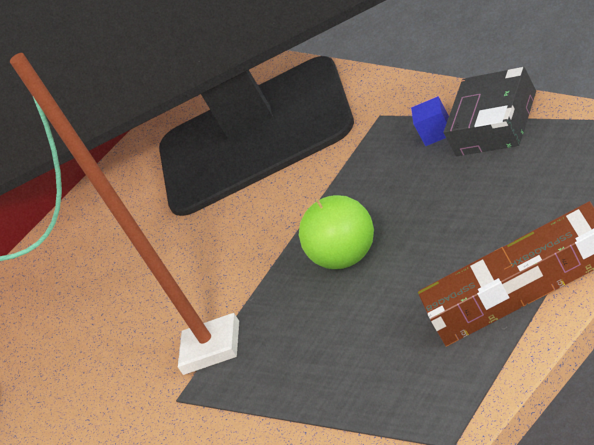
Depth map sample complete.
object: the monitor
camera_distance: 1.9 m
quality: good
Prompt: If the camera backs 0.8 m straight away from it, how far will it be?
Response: 2.7 m

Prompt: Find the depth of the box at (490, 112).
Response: roughly 1.74 m

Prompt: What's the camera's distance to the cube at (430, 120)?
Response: roughly 1.79 m

